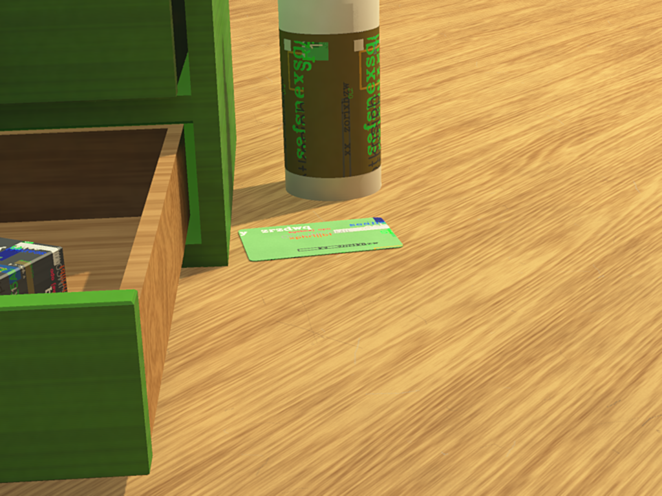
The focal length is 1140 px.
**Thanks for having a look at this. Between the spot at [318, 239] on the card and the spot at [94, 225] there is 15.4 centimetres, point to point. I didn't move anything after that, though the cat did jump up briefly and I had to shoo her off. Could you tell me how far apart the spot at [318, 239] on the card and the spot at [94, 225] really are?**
15.4 centimetres

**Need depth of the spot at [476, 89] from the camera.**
125.2 centimetres

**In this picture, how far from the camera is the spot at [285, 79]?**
87.4 centimetres

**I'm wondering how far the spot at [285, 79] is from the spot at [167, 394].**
35.6 centimetres

